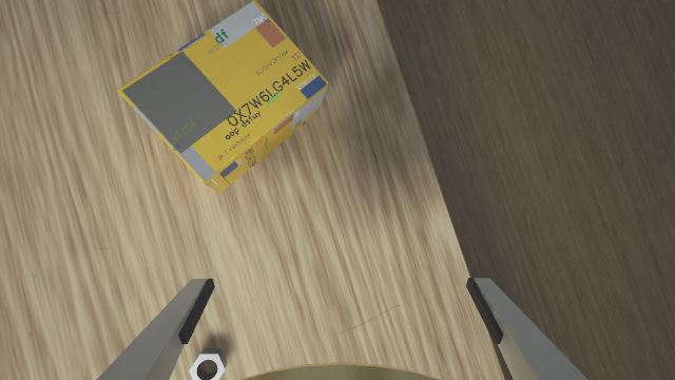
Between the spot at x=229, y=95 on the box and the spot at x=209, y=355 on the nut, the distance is 0.14 metres.
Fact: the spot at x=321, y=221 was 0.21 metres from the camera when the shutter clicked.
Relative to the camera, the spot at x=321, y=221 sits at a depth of 0.21 metres.
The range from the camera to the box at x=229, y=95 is 0.16 metres.
